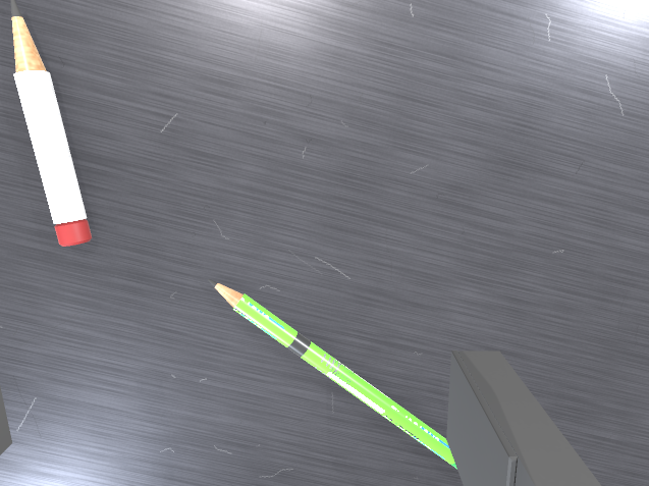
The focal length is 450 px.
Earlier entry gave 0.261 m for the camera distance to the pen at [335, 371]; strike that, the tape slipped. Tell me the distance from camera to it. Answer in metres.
0.19 m.
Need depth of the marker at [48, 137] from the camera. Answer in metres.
0.167 m.
